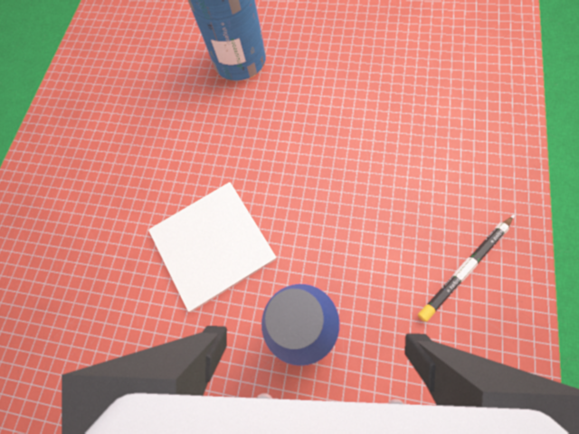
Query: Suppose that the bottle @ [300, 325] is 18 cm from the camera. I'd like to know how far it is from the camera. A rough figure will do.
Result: 18 cm
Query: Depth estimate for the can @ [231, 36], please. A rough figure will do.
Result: ~37 cm
